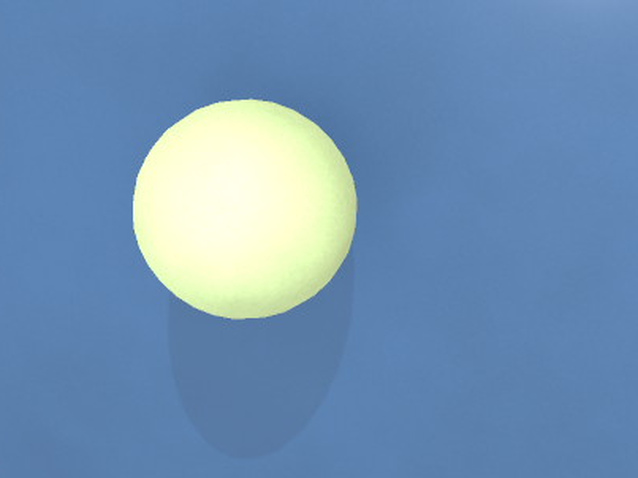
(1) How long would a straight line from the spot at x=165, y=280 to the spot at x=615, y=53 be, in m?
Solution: 0.095 m
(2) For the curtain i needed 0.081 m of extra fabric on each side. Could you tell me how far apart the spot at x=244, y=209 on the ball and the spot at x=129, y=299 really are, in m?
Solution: 0.079 m
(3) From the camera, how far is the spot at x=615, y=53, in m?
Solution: 0.176 m
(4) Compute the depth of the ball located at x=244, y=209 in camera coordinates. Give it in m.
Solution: 0.172 m
